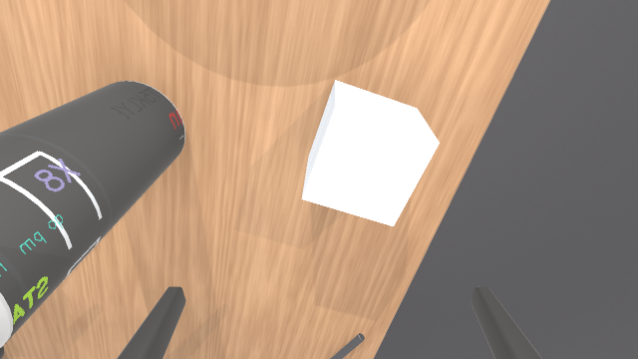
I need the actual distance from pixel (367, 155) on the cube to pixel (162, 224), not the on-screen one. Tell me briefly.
From pixel (367, 155) on the cube to pixel (162, 224) it is 16.3 centimetres.
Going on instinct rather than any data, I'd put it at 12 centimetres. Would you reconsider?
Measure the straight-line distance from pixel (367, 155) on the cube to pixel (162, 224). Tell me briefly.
Measured in 3D, the distance from pixel (367, 155) on the cube to pixel (162, 224) is 16.3 centimetres.
